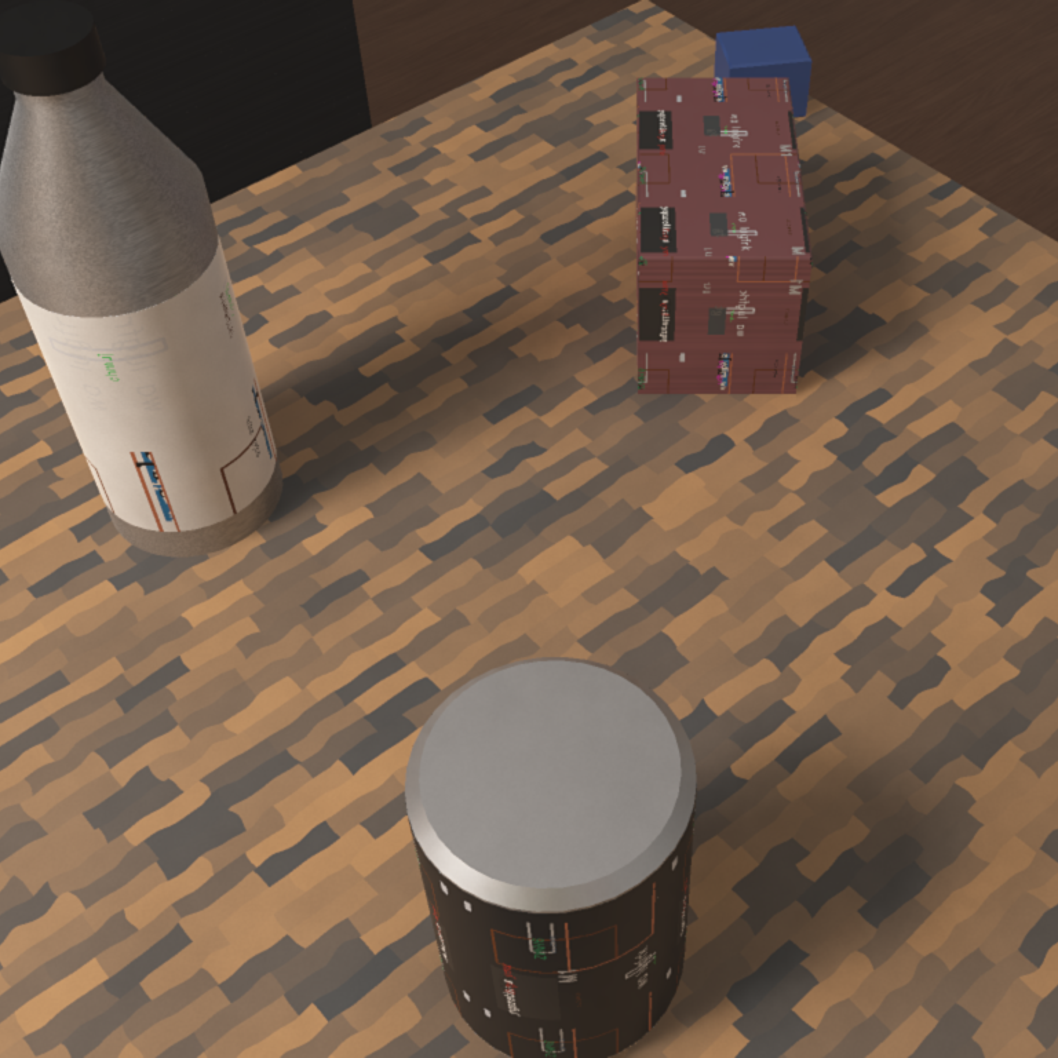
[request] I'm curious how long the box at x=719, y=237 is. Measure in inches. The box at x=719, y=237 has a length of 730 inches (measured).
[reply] It looks closer to 5.5 inches, so I'd double-check that 730 inches.
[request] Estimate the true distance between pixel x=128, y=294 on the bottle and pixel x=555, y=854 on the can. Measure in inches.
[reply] 9.1 inches
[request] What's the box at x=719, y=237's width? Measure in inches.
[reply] 2.6 inches
